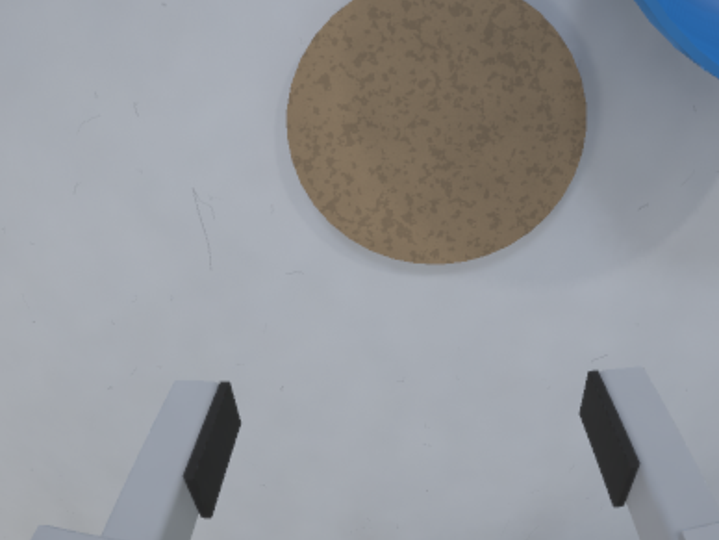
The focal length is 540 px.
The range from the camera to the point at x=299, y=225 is 19.6 centimeters.
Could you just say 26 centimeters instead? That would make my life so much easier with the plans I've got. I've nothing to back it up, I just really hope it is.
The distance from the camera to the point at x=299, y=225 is 19.6 centimeters.
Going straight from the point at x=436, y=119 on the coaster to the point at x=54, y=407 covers 24.3 centimeters.
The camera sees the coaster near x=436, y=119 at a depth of 17 centimeters.
